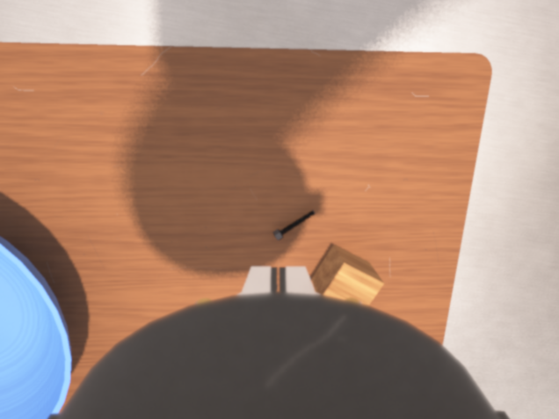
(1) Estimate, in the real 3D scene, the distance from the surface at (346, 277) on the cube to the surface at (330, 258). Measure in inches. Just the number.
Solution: 0.8
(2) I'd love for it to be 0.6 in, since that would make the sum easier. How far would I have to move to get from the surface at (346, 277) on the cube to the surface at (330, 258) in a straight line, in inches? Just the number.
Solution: 0.8
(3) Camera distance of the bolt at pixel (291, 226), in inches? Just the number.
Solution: 8.1
